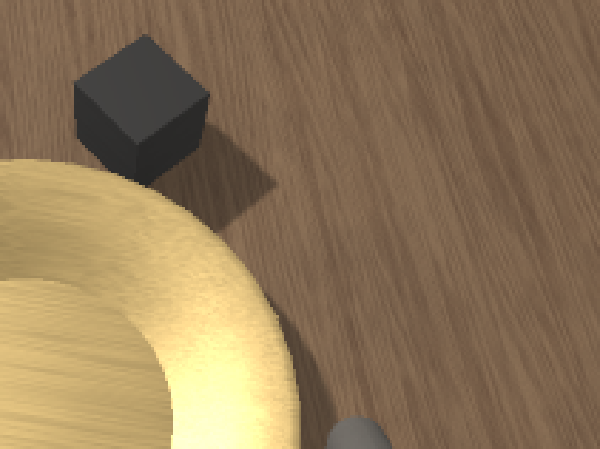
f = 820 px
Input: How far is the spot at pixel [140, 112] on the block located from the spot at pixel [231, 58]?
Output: 0.073 meters
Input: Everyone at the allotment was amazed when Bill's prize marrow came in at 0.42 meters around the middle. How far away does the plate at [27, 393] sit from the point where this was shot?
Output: 0.25 meters
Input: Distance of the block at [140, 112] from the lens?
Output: 0.276 meters
